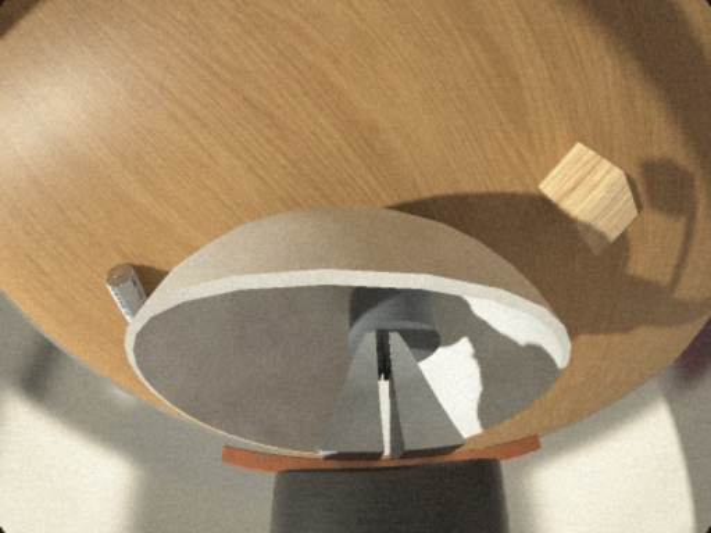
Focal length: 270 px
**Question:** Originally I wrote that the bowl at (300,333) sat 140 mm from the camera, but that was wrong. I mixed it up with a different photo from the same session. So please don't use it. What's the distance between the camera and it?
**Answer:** 161 mm

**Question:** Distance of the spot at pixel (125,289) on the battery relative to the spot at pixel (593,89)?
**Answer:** 258 mm

